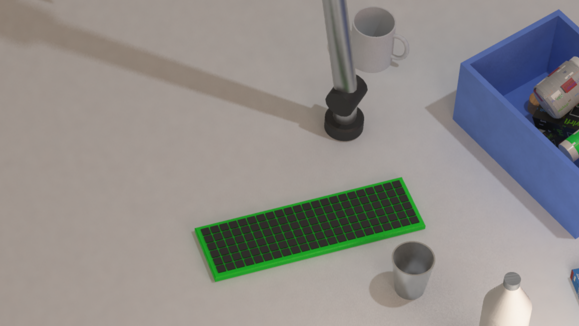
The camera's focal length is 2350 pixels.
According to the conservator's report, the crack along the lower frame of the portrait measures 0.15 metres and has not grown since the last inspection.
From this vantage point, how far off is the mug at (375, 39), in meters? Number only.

4.8

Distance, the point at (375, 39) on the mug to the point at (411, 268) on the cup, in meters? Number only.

0.54

